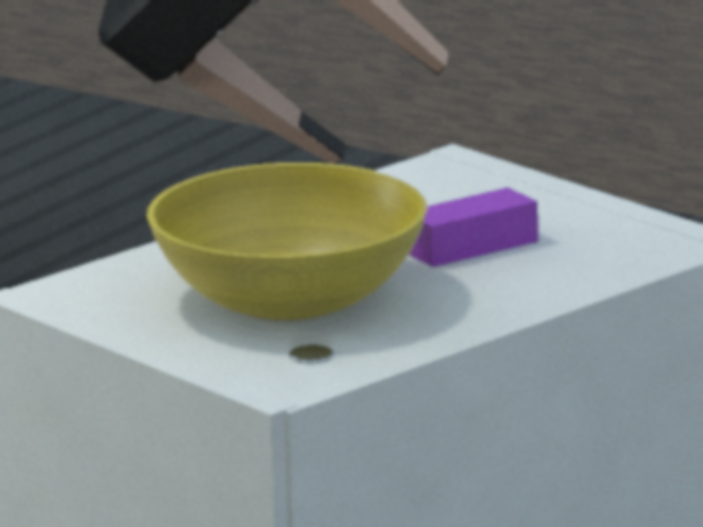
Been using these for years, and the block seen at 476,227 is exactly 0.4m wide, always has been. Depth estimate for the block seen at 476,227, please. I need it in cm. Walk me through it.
0.4m can't be right, so I'll go by the picture.
True span ≈ 3.0 cm
Edge pixels: (466, 198), (479, 253)
Span in pixels = sqrt((479 - 466)^2 + (253 - 198)^2) = 57 px
Focal length ≈ 4460 px
Distance from the camera = focal length * true span / span in pixels = 4460 * 3.0 / 57 = 234.7 cm
